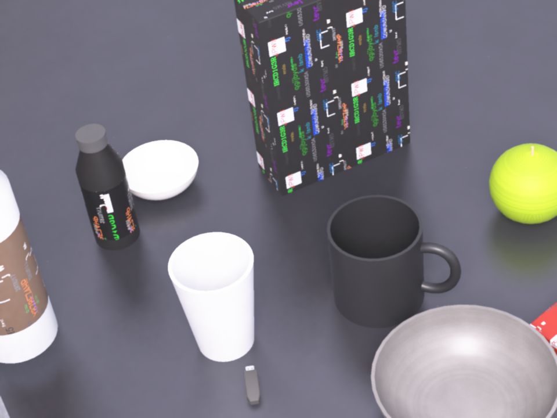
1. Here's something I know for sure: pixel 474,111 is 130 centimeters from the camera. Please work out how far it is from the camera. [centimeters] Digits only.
130
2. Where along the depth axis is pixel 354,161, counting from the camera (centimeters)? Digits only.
124.8
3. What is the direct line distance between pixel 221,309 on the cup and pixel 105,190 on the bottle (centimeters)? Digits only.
20.3
